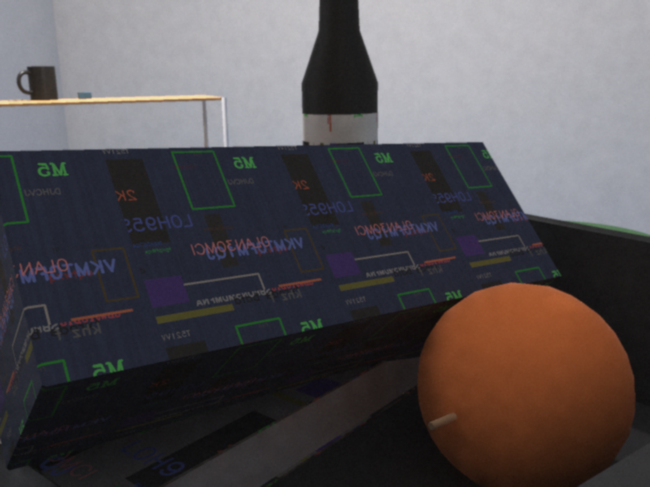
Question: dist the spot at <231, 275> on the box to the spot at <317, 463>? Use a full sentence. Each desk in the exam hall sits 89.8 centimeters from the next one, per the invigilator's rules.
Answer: Measured in 3D, the distance from the spot at <231, 275> on the box to the spot at <317, 463> is 9.5 centimeters.

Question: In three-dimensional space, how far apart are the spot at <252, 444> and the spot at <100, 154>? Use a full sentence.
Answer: From the spot at <252, 444> to the spot at <100, 154> it is 10.9 centimeters.

